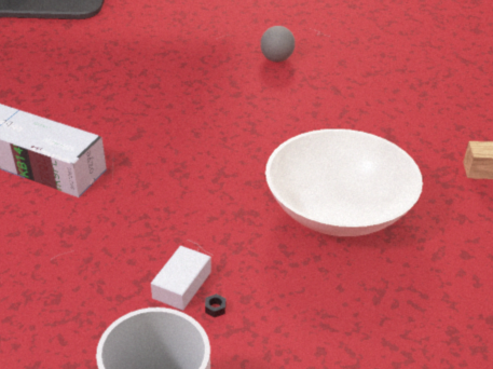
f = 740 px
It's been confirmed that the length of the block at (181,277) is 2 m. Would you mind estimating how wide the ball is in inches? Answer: approx. 1.5 in
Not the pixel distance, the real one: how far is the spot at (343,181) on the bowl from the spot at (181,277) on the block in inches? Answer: approx. 7.9 in
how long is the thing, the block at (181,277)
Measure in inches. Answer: Roughly 2 in. The 2 m figure must have the wrong number or unit.
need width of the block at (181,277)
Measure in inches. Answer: approx. 1.3 in
